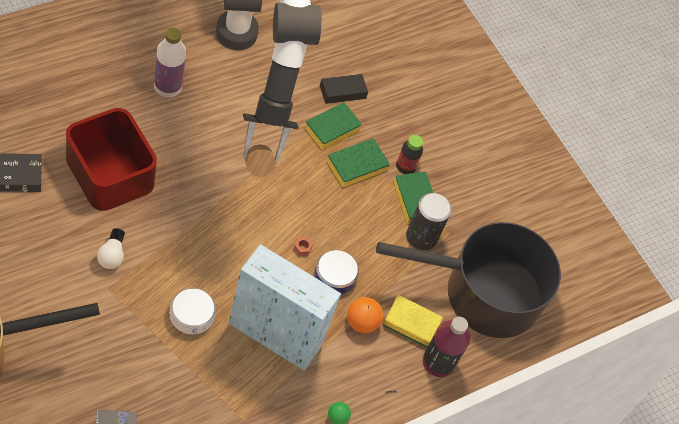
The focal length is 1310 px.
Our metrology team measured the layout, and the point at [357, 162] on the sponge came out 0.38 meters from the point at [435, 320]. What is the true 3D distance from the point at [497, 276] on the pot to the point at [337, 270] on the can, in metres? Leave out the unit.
0.33
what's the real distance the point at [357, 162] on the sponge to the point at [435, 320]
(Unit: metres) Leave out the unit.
0.38
